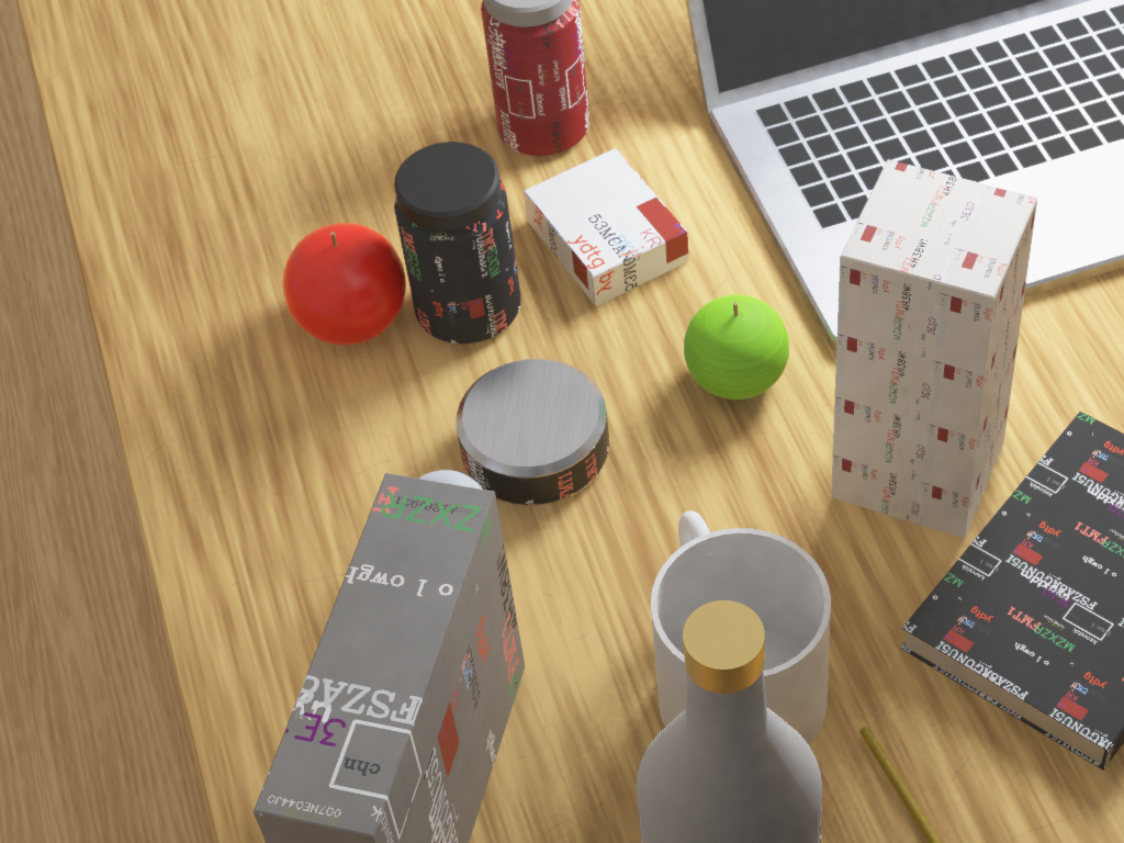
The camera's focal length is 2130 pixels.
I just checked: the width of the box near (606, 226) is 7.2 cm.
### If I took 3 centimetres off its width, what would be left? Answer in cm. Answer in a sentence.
It works out to 4.2 centimetres.

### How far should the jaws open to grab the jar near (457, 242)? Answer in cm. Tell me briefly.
6.4 centimetres wide.

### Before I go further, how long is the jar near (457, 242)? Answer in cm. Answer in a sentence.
It's 12.4 centimetres long.

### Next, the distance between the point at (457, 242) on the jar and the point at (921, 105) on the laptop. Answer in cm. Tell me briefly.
34.5 centimetres

